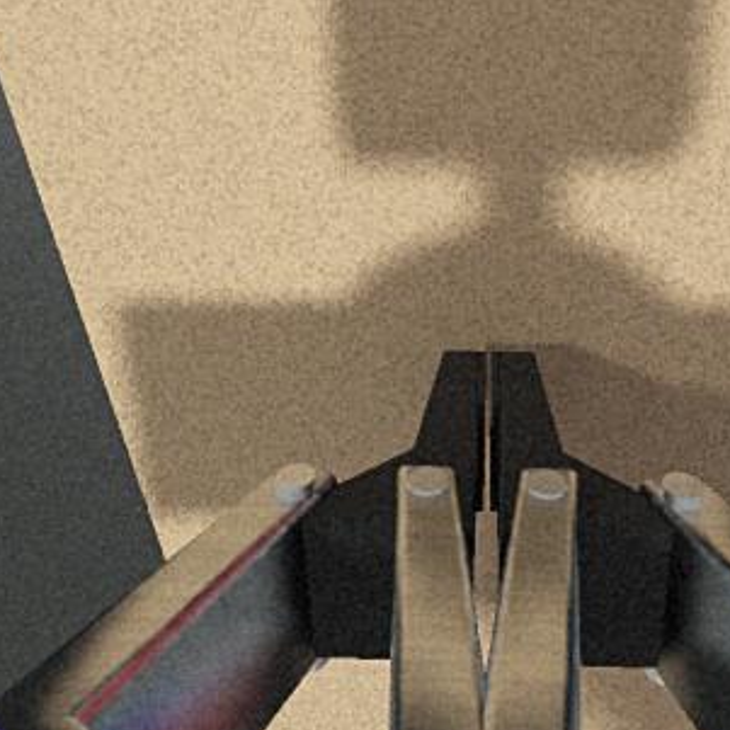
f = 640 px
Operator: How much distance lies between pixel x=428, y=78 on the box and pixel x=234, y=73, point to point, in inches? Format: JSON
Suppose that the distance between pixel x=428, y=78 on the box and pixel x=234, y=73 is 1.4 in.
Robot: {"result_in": 1.4}
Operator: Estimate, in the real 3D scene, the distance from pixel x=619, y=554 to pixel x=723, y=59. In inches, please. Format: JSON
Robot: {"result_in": 3.4}
